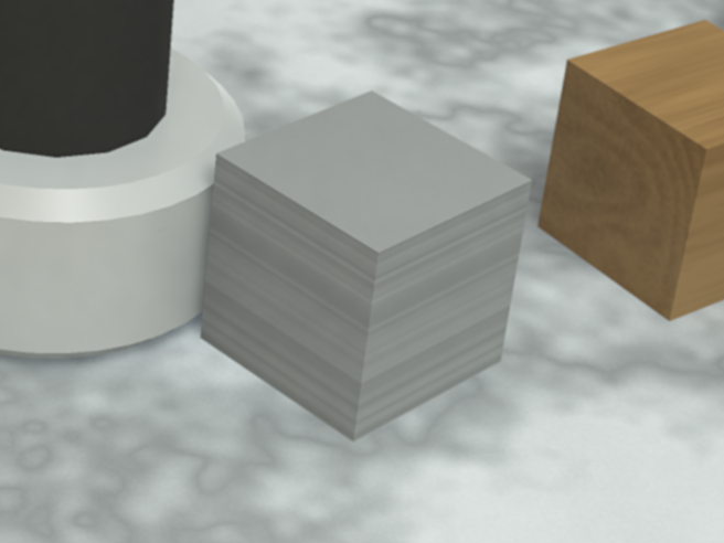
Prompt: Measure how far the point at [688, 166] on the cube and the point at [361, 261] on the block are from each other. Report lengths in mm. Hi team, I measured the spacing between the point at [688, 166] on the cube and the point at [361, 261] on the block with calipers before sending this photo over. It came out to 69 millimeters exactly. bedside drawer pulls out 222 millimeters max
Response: 69 millimeters

